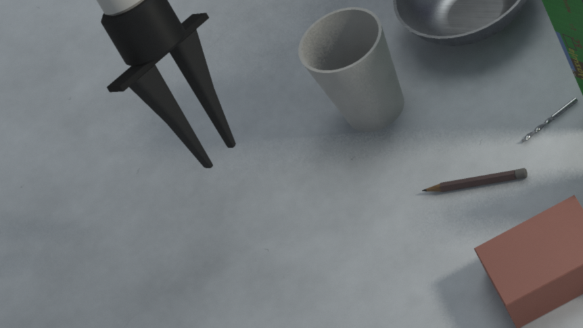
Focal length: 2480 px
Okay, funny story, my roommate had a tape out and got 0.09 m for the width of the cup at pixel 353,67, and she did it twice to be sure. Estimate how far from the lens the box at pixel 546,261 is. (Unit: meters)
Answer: 2.6 m
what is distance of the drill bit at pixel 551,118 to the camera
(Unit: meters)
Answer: 2.8 m
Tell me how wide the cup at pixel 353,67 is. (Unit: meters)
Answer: 0.09 m
